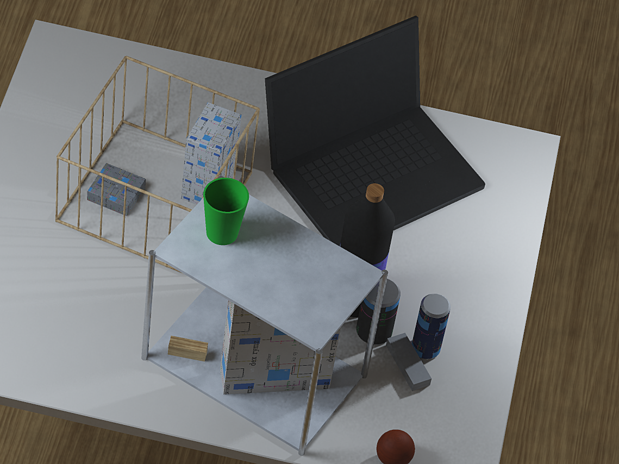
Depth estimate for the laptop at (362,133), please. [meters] roughly 4.49m
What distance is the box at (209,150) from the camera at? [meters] roughly 4.23m
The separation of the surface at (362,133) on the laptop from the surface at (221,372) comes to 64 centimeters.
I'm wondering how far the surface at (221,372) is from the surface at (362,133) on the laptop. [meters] 0.64m
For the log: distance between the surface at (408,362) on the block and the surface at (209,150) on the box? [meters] roughly 0.53m
